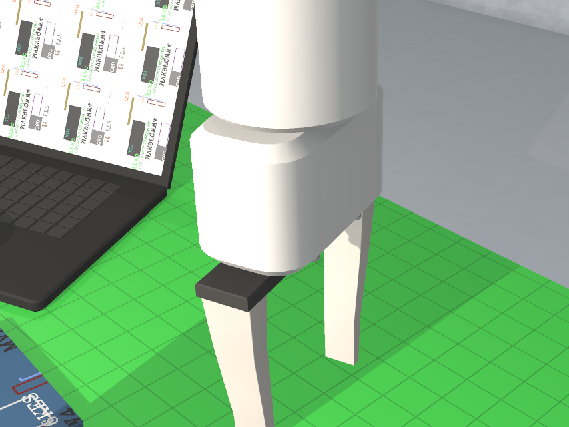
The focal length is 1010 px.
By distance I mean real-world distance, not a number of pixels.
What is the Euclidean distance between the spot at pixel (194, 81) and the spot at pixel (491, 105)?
87.4 cm
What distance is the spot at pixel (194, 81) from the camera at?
299.3 cm
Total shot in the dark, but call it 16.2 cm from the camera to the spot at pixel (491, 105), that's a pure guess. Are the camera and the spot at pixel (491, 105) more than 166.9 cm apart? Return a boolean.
true
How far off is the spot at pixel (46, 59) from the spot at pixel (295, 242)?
79.2 cm
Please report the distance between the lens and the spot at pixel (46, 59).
107.5 cm
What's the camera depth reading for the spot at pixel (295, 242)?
34.8 cm
